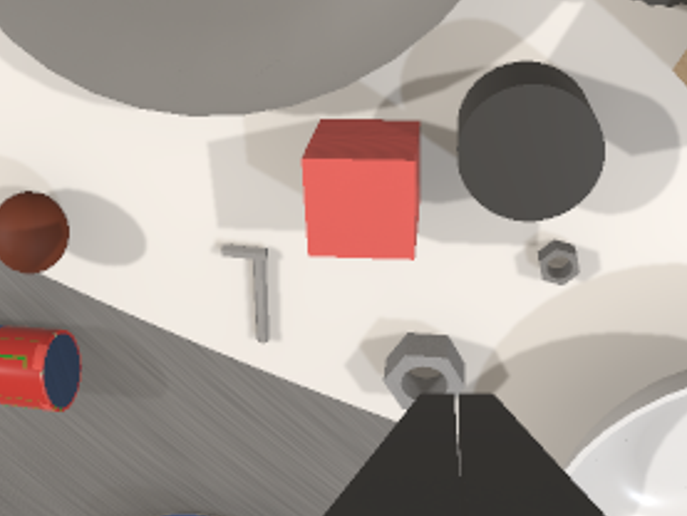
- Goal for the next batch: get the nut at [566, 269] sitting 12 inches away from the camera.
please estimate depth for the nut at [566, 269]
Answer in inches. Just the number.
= 10
